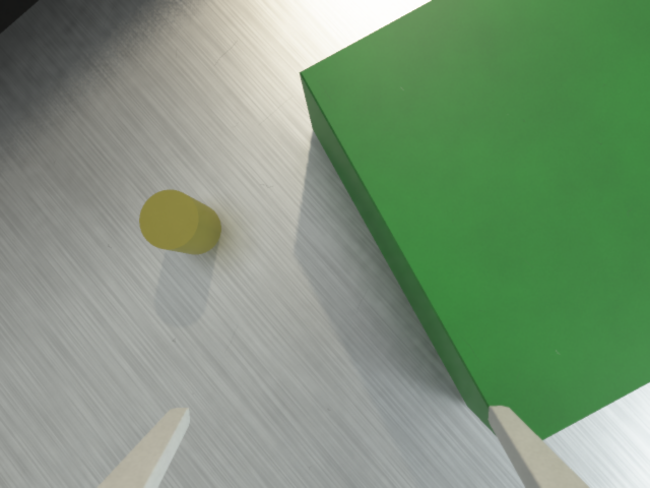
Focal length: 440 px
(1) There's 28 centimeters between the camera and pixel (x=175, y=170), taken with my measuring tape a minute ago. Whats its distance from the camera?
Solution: 28 centimeters
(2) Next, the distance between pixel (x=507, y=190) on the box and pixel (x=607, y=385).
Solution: 9.1 centimeters
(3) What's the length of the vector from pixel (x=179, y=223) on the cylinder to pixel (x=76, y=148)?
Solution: 11.1 centimeters
